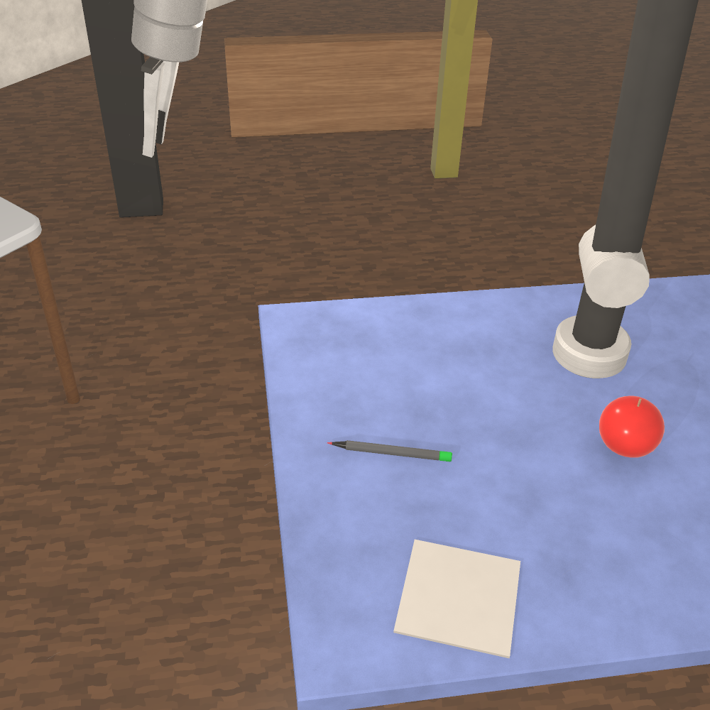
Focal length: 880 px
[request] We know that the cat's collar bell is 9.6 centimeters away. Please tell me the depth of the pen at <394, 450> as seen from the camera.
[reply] 99.3 centimeters
